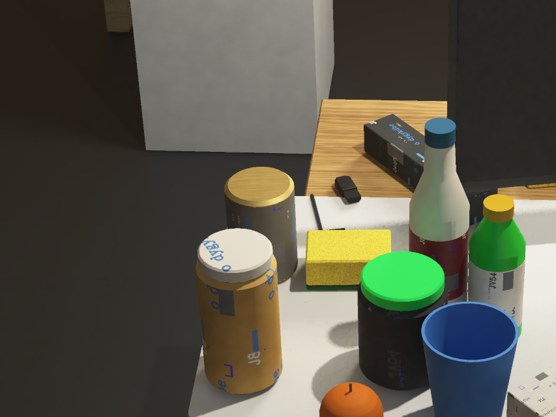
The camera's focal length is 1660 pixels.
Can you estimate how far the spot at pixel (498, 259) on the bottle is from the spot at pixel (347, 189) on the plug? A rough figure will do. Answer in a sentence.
The Euclidean distance from the spot at pixel (347, 189) on the plug to the spot at pixel (498, 259) on the bottle measures 0.3 m.
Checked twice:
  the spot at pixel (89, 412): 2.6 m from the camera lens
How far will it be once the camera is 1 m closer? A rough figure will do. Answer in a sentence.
It works out to 1.6 m.
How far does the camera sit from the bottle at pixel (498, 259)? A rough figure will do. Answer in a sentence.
The range from the camera to the bottle at pixel (498, 259) is 1.6 m.
